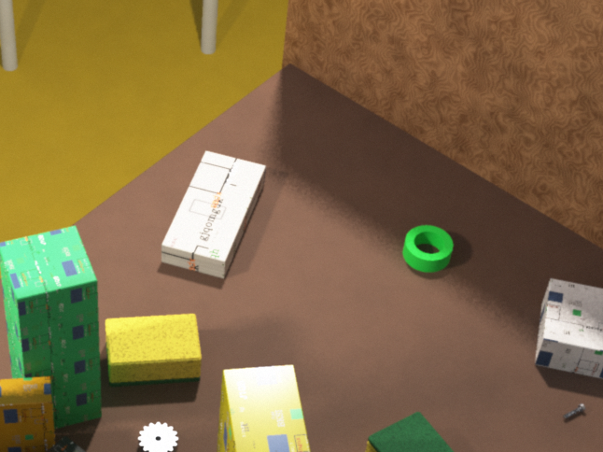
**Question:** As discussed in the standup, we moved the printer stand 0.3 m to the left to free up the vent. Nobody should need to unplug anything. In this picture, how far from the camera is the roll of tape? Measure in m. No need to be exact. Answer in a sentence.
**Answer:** The depth of the roll of tape is 1.5 m.

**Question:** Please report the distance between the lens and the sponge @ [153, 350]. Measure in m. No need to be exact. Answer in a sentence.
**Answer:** The sponge @ [153, 350] is at a depth of 1.4 m.

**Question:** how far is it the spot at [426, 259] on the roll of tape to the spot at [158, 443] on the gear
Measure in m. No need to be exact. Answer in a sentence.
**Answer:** The segment joining the spot at [426, 259] on the roll of tape and the spot at [158, 443] on the gear has a length of 0.4 m.

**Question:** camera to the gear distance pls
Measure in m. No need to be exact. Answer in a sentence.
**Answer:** Along the camera's viewing axis, the gear is 1.4 m out.

